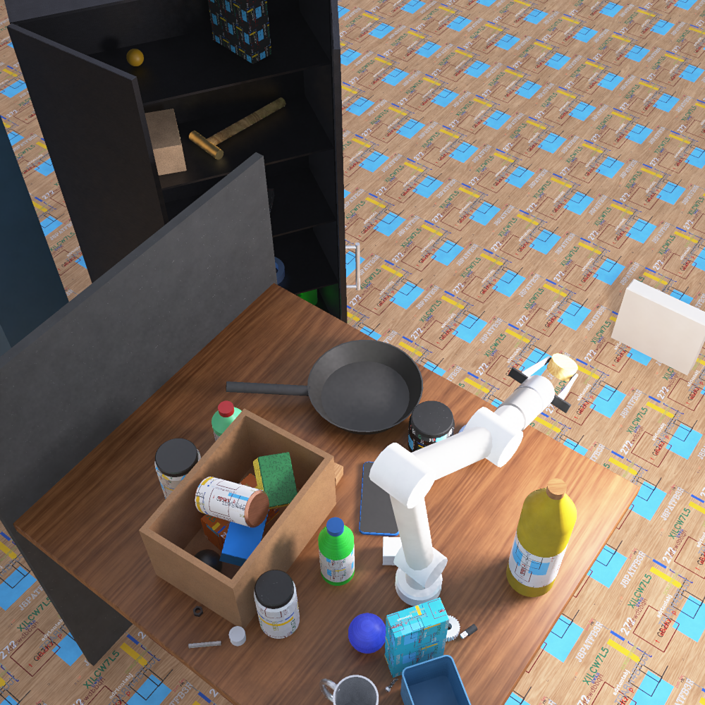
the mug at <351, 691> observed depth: 1.53 metres.
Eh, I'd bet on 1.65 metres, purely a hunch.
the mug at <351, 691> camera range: 1.53 metres.
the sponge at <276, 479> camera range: 1.66 metres.
